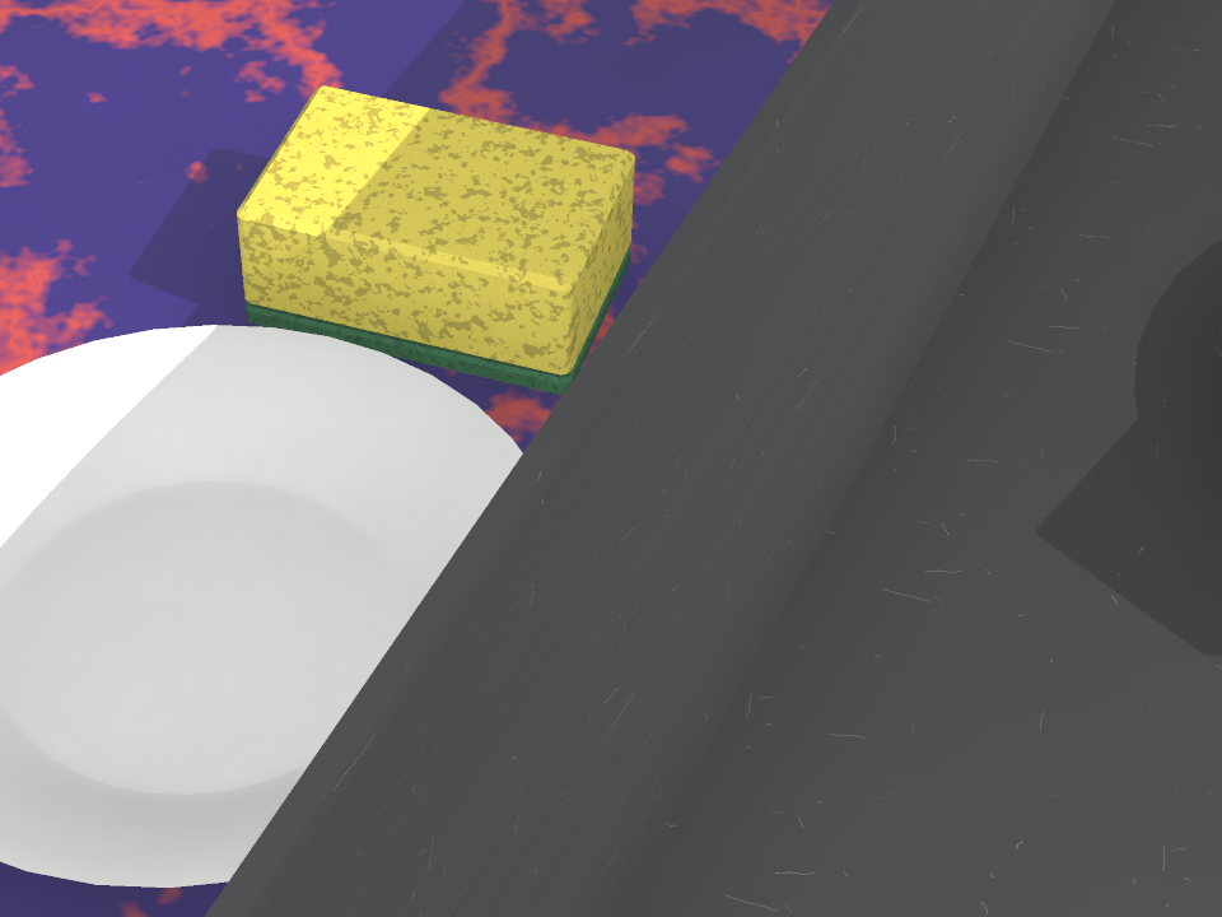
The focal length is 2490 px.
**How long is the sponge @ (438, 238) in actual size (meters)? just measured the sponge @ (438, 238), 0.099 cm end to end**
0.099 cm can't be right. It looks like about 0.099 m.

